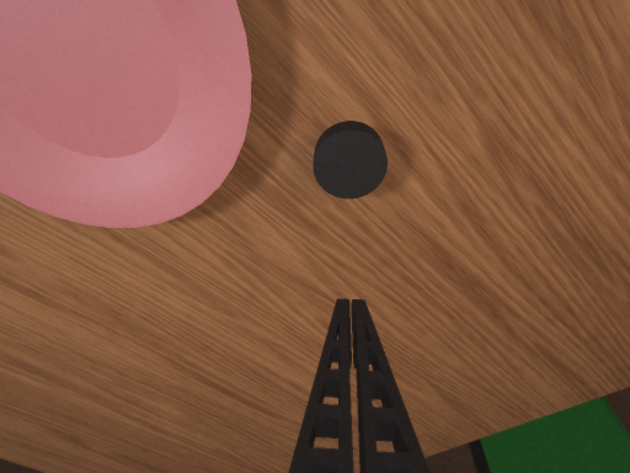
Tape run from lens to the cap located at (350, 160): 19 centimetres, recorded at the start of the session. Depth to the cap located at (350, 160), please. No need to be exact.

19 centimetres.

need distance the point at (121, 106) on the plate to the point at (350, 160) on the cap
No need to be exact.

13 centimetres.

